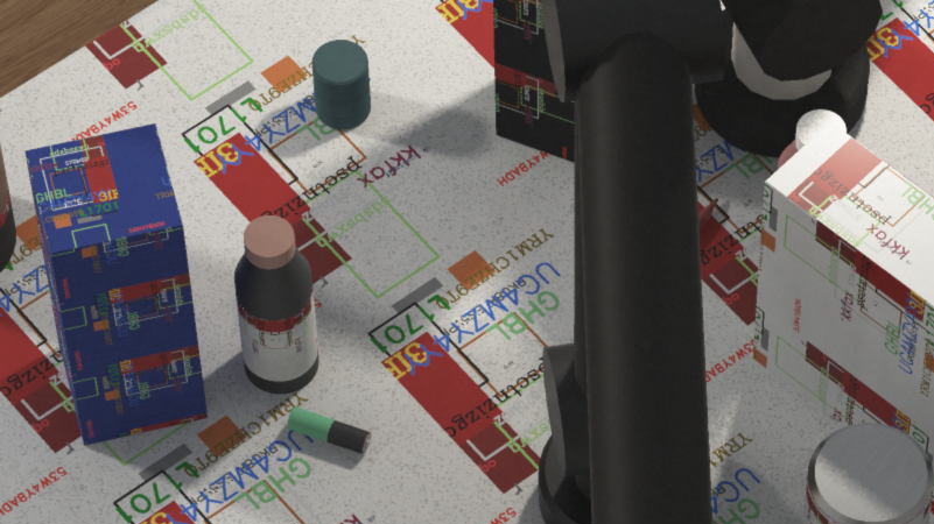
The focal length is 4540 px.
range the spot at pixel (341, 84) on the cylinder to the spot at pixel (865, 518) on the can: 0.48m
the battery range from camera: 2.76m
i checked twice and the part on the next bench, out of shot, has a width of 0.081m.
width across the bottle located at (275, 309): 0.04m
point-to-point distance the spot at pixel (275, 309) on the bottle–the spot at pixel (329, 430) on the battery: 0.09m
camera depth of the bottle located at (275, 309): 2.71m
